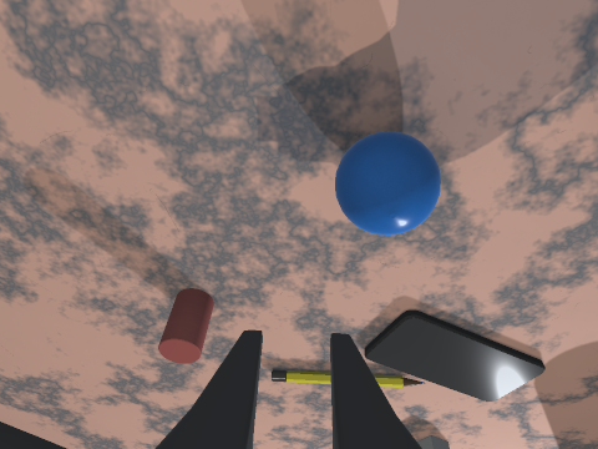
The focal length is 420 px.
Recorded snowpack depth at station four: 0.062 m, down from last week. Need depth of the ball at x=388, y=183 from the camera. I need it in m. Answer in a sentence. It's about 0.202 m away.
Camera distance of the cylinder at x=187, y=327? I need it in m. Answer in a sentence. That's 0.307 m.
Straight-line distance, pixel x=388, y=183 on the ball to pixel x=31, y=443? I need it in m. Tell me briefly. Somewhere around 0.588 m.
